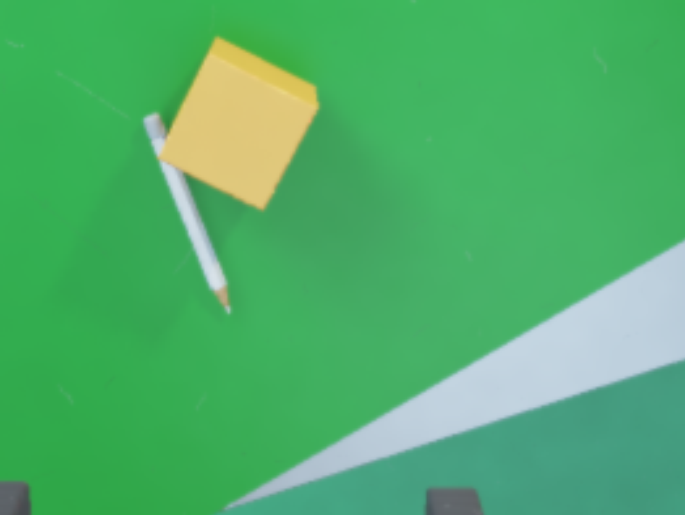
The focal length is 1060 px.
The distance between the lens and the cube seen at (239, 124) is 44.9 centimeters.
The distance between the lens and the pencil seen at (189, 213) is 50.7 centimeters.
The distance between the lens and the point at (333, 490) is 147.2 centimeters.
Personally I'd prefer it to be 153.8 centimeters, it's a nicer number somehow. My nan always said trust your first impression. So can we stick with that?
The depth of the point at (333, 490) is 147.2 centimeters.
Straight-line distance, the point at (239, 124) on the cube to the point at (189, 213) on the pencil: 7.4 centimeters.
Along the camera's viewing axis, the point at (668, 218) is 52.9 centimeters out.
